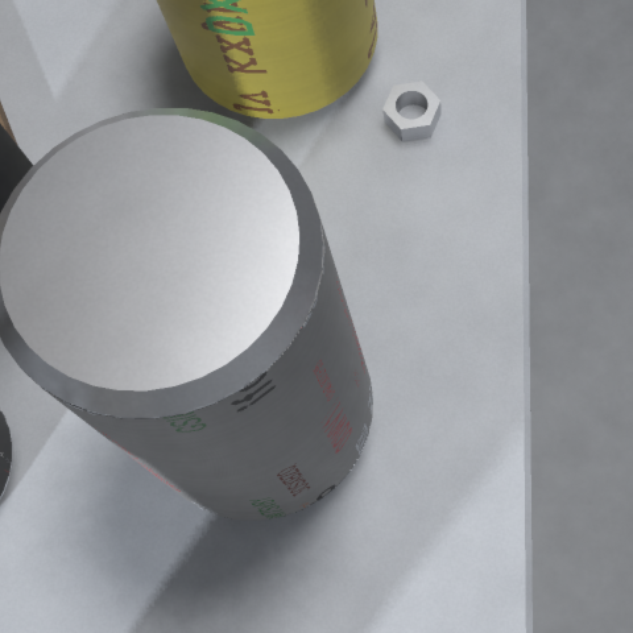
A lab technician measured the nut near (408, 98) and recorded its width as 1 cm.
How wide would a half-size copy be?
0.5 cm.
